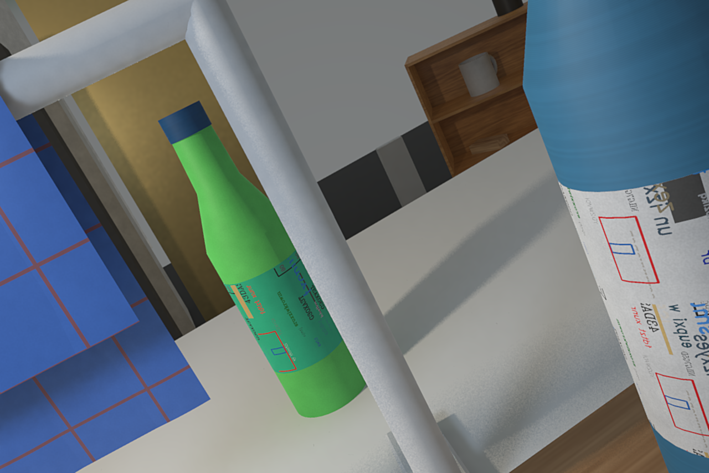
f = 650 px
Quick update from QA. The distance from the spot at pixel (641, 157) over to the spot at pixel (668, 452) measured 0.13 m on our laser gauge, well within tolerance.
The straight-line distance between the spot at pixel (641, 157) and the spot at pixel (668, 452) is 0.13 m.
